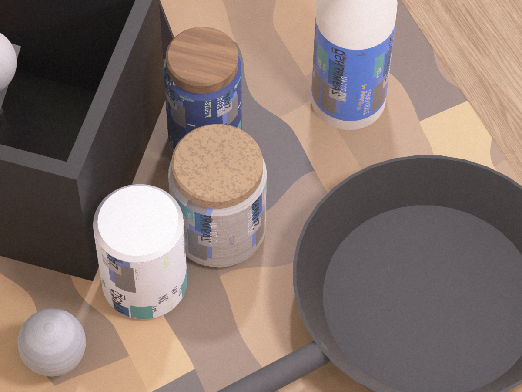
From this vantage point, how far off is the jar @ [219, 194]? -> 1.44 meters
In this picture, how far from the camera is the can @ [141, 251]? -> 1.42 meters
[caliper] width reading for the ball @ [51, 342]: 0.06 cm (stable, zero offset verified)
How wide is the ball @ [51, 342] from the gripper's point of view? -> About 0.06 meters, going by the photo. Is 0.06 cm a typo?
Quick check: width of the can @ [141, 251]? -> 0.07 meters
